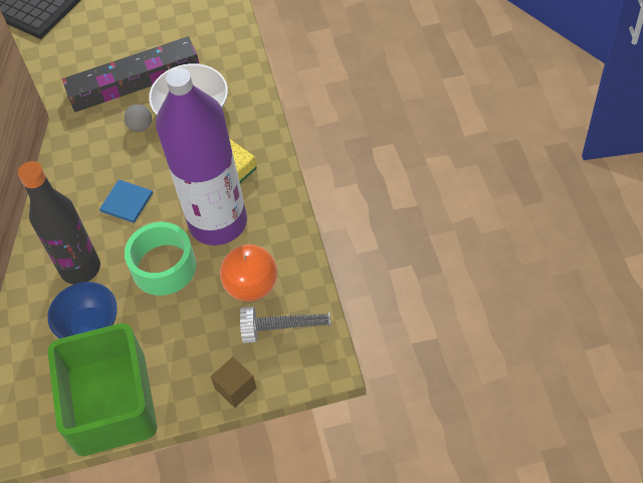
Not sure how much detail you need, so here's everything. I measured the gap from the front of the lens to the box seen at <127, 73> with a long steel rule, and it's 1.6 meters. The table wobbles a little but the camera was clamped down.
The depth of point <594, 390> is 1.99 meters.
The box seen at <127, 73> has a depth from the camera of 1.6 meters.
